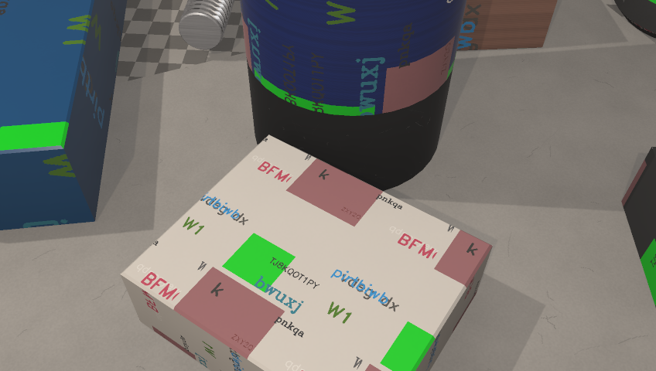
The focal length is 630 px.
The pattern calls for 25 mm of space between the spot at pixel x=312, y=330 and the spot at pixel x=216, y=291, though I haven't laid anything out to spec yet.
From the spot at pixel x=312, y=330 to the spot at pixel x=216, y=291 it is 29 mm.
